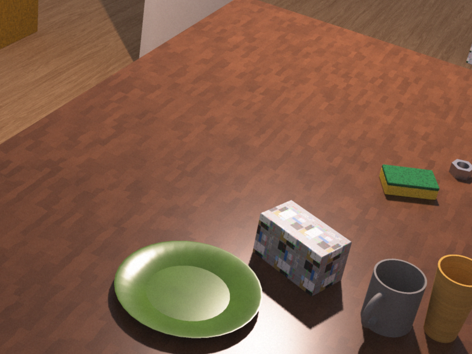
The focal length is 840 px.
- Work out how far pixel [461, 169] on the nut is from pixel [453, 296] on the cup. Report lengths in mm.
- 490 millimeters
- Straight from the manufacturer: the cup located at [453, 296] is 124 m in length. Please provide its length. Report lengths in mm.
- I think there's been a mix-up: it looks like 124 millimeters, not 124 m.
